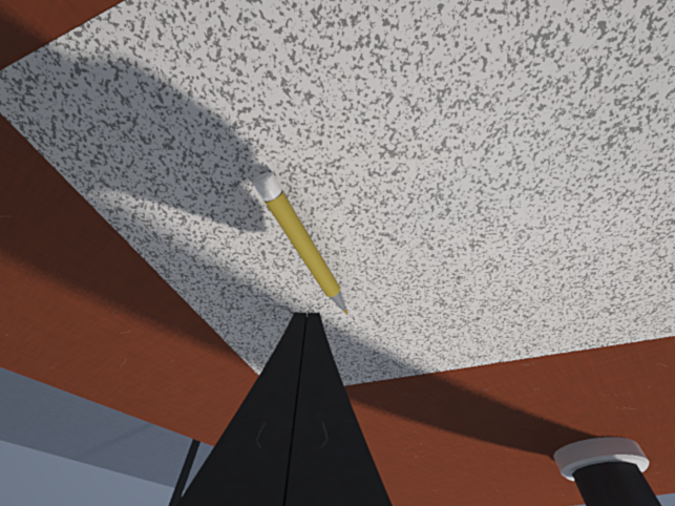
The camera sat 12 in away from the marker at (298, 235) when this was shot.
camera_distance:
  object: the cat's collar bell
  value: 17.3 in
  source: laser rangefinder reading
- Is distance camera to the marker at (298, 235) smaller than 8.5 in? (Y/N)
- N
